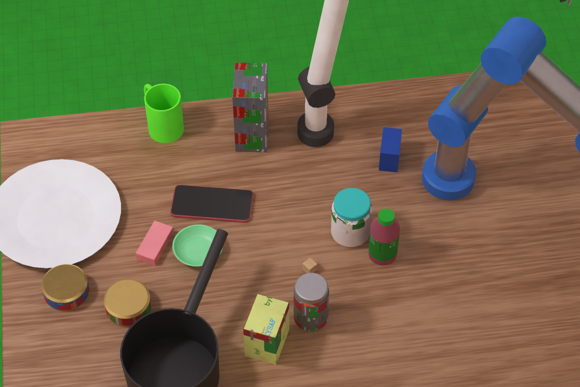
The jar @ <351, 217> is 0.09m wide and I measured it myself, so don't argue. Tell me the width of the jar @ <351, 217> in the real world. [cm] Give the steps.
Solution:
Real size: about 9.0 cm (your figure)
Answer: 9.0 cm
